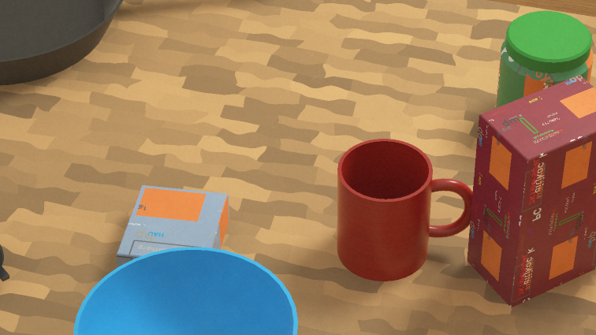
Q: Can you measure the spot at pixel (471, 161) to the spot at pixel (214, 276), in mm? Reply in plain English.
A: Straight line: 284 millimetres.
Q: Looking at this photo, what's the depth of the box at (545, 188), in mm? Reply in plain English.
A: 1138 millimetres or so.
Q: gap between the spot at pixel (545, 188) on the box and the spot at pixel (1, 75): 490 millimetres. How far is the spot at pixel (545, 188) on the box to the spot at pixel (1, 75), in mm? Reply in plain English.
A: Straight line: 490 millimetres.
